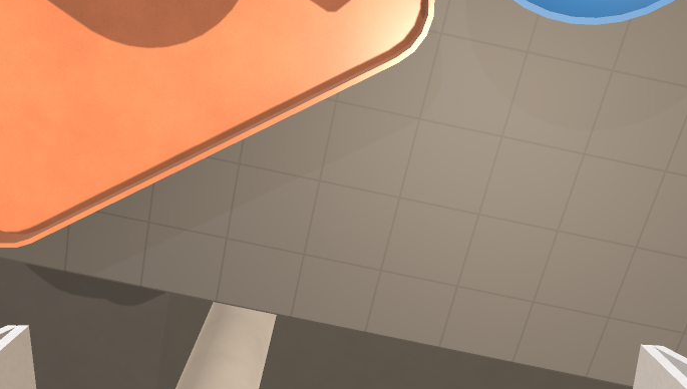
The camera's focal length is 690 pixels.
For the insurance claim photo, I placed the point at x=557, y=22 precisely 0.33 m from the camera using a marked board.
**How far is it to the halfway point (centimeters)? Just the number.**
16.5

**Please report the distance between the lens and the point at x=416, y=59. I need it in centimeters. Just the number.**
33.7

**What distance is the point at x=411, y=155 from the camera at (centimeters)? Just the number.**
35.2

